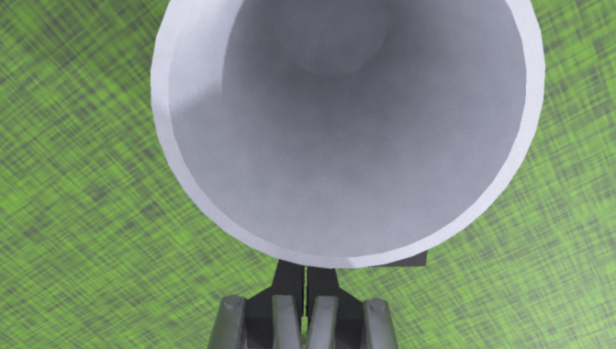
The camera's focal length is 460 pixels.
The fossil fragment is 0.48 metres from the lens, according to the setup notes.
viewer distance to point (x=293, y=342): 0.12 metres
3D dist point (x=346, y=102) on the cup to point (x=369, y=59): 0.03 metres
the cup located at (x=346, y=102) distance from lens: 0.15 metres
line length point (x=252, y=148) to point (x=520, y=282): 0.18 metres
